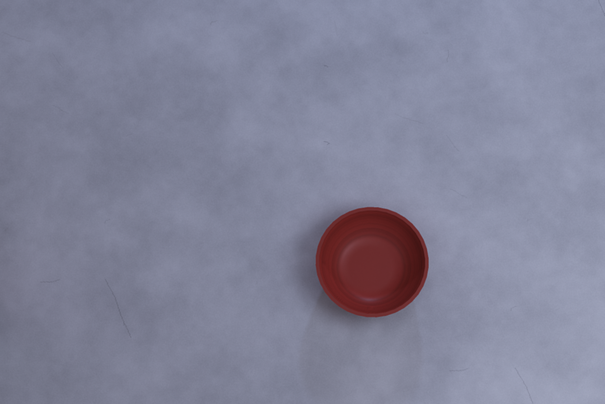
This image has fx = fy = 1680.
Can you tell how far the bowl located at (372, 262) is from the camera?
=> The depth of the bowl located at (372, 262) is 4.7 ft.
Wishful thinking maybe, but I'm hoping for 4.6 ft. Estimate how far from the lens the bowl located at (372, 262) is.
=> The bowl located at (372, 262) is at a depth of 4.7 ft.
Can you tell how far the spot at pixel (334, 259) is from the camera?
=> The spot at pixel (334, 259) is at a depth of 4.7 ft.
